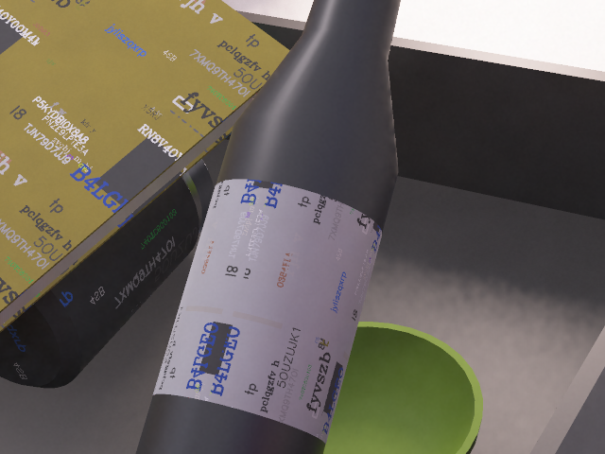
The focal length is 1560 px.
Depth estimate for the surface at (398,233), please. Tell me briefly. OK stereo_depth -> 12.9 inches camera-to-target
12.9 inches.

